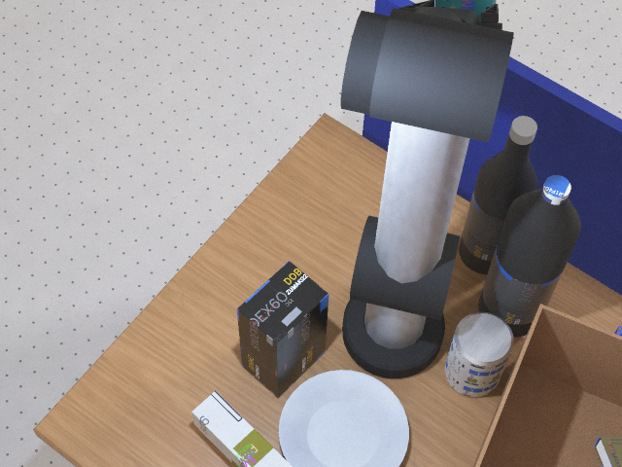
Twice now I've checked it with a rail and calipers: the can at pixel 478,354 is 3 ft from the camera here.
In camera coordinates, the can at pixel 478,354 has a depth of 3 ft.
